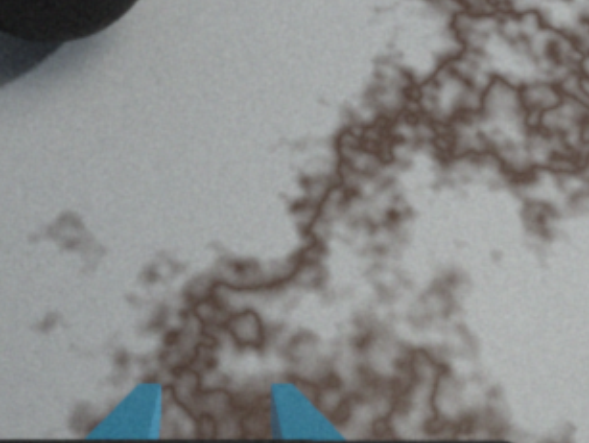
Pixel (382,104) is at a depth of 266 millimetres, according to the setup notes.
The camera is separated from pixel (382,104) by 266 millimetres.
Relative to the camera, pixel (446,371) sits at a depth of 236 millimetres.
